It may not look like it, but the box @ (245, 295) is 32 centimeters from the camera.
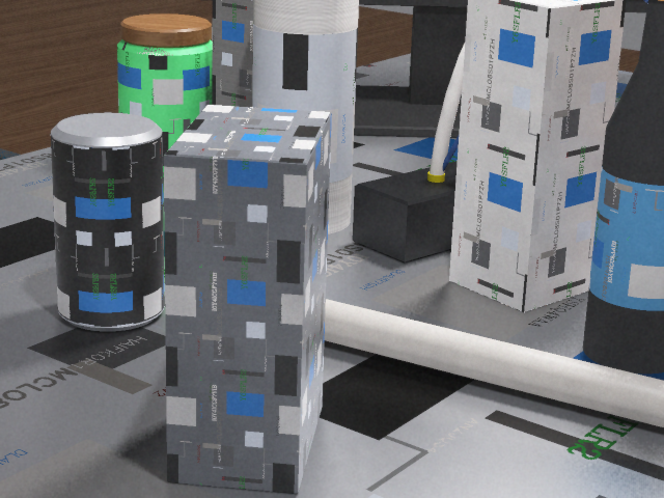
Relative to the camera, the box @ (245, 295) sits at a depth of 32 centimeters.
